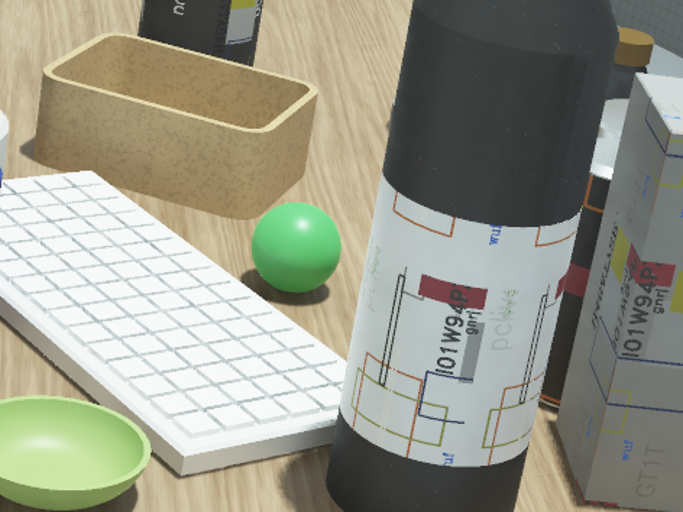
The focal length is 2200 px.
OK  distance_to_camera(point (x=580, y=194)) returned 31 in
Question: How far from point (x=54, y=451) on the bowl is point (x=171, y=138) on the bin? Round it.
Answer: Between point (x=171, y=138) on the bin and point (x=54, y=451) on the bowl, the distance is 11 in.

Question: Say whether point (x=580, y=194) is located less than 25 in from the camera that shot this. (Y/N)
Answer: N.

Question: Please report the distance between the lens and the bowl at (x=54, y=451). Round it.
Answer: The z-distance from the camera to the bowl at (x=54, y=451) is 33 in.

